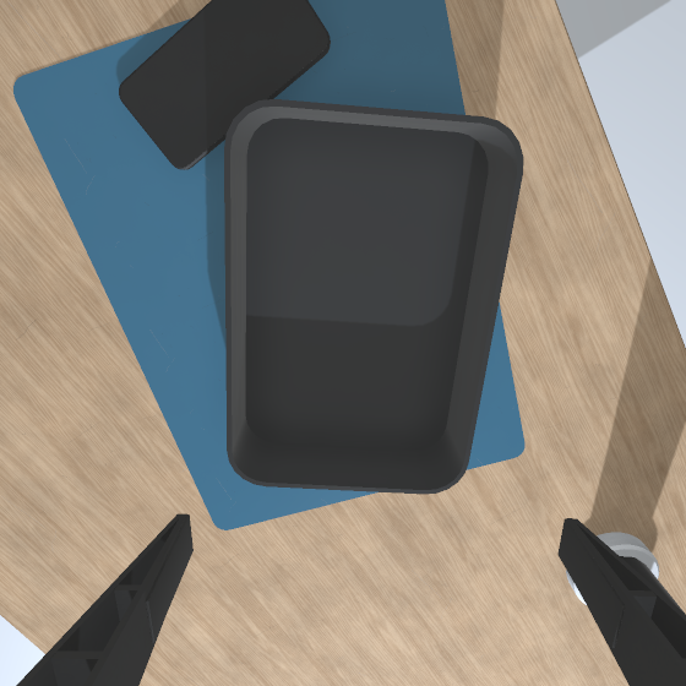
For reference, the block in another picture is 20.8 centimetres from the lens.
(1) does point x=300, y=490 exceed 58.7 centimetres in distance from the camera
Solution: No.
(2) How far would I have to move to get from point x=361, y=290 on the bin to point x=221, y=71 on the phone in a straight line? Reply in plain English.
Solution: approx 19.6 centimetres
